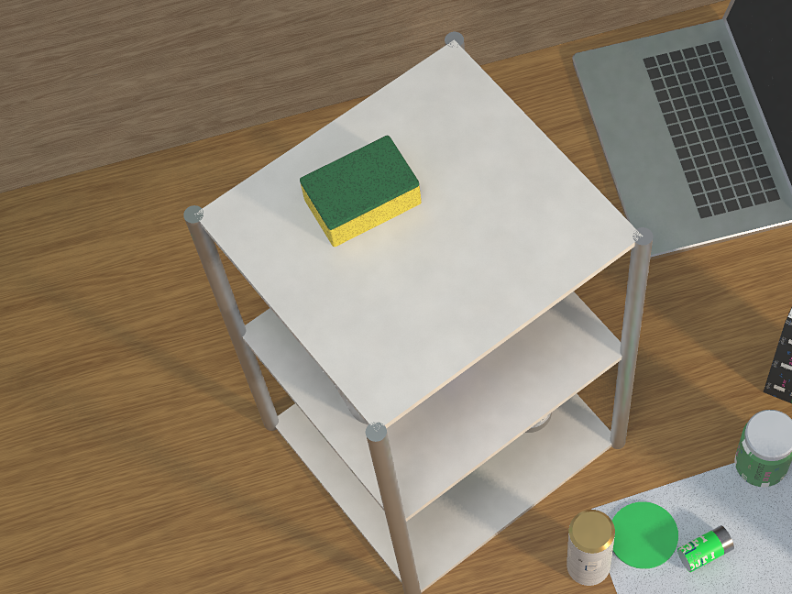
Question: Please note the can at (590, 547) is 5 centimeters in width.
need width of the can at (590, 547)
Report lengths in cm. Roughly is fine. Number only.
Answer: 5

